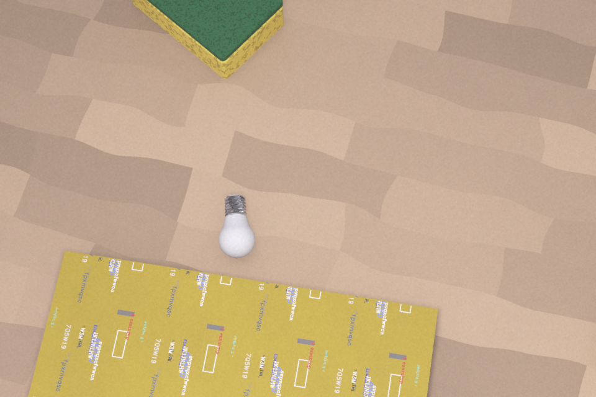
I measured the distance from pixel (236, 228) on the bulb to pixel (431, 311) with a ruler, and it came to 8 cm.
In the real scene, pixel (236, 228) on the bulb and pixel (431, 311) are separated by 8 cm, point to point.
